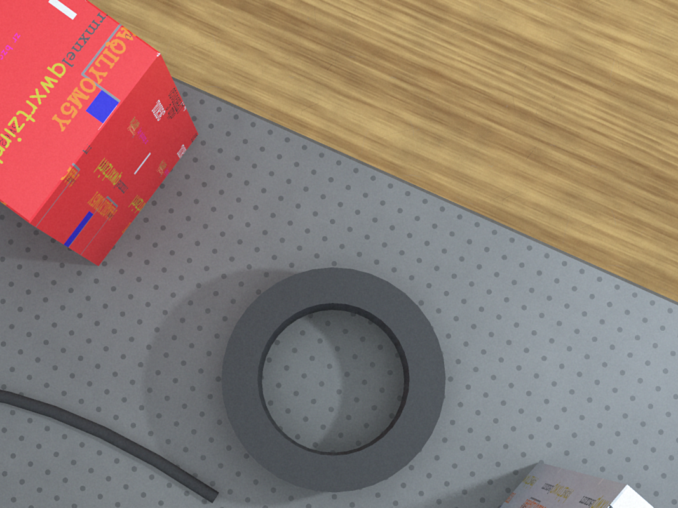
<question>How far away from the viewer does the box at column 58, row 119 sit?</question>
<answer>~56 cm</answer>
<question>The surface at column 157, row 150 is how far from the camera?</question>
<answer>~67.2 cm</answer>
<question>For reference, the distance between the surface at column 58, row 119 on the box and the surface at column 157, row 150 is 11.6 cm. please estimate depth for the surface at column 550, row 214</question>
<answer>~151.4 cm</answer>
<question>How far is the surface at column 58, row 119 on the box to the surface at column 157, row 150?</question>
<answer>11.6 cm</answer>
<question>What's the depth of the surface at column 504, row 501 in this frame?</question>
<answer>~71.5 cm</answer>
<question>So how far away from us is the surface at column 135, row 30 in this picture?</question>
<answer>~153.4 cm</answer>
